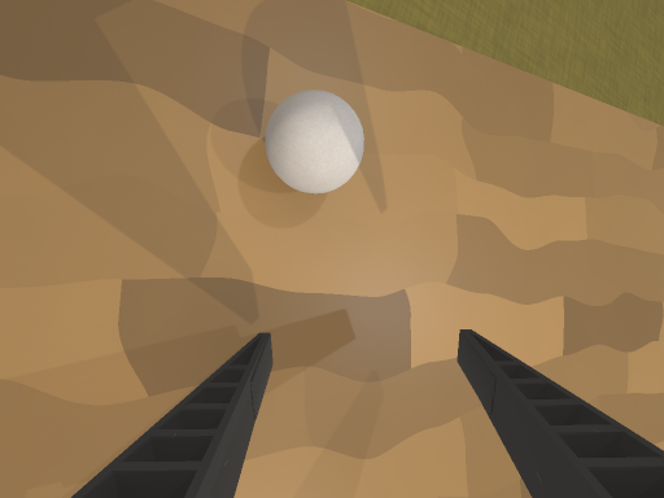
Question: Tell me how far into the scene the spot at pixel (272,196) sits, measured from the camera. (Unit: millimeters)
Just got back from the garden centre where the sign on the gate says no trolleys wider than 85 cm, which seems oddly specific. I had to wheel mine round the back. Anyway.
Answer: Roughly 159 mm.

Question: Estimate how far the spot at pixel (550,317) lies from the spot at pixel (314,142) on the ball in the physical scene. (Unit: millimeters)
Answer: My estimate is 209 mm.

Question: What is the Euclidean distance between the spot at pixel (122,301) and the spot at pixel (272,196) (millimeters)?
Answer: Approximately 76 mm.

